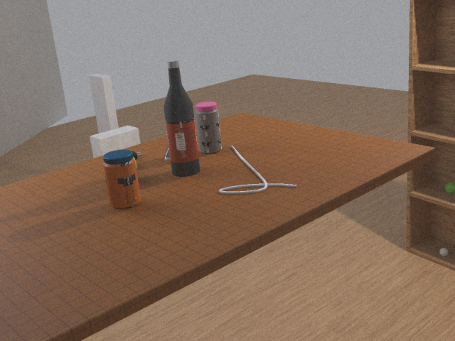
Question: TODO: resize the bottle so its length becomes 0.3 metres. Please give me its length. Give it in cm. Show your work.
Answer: Distance ≈ 150.3 cm
Endpoints: (172, 59), (187, 176)
Size in the image = √((187 − 172)² + (176 − 59)²) = 118 px
Focal length ≈ 580 px
Actual size = distance × size in the image ÷ focal length = 150.3 × 118 ÷ 580 = 30.6 cm
